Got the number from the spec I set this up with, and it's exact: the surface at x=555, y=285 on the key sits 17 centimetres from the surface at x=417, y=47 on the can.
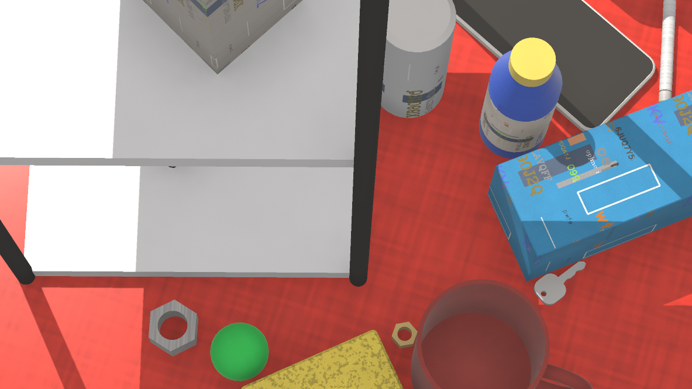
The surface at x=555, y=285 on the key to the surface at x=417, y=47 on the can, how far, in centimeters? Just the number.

17

